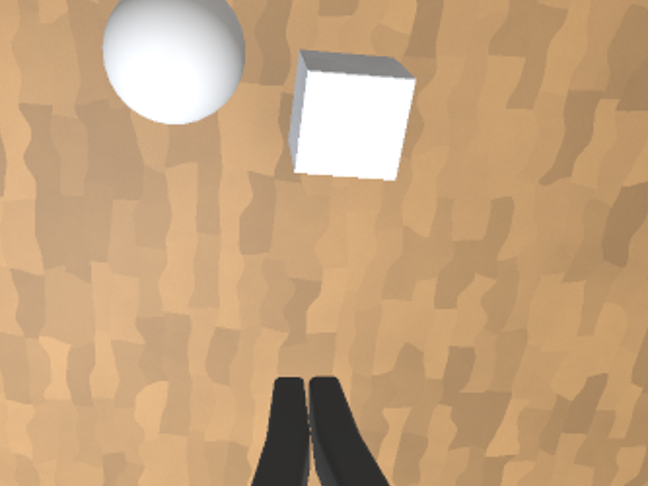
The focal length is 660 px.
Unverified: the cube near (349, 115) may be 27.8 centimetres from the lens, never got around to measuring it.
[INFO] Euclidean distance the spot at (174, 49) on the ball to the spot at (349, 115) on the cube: 5.2 centimetres
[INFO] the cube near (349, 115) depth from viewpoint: 18.4 centimetres
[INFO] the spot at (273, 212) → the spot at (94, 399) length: 10.9 centimetres
